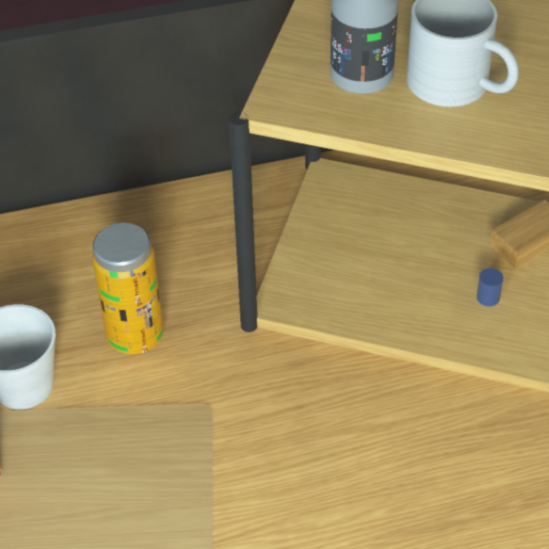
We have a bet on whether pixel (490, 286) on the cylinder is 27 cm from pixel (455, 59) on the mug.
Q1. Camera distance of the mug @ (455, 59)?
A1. 118.4 cm

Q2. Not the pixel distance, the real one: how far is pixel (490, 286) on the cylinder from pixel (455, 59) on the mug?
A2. 33 cm

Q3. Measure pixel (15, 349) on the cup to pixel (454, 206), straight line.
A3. 54.5 cm

